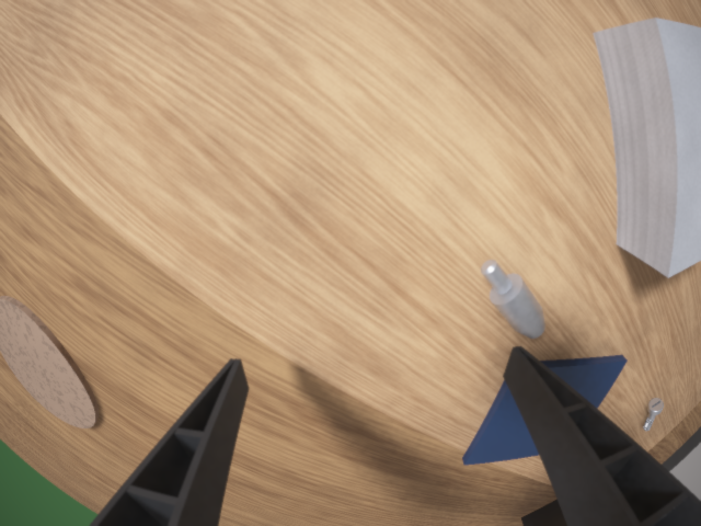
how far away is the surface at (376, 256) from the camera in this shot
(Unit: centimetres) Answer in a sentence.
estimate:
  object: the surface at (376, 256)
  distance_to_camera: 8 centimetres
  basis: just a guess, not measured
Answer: Its depth is about 9.2 centimetres.
